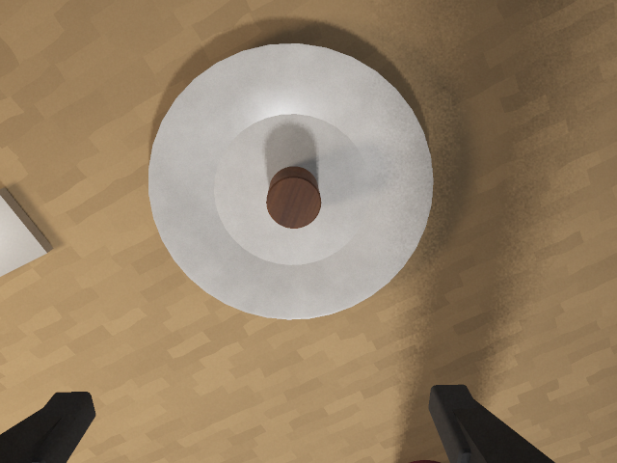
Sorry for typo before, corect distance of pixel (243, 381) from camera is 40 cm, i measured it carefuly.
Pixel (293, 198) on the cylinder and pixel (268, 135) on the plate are 5.8 cm apart.
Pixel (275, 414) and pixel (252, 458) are 7 cm apart.
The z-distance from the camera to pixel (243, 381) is 40 cm.
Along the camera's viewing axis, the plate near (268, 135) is 30.7 cm out.
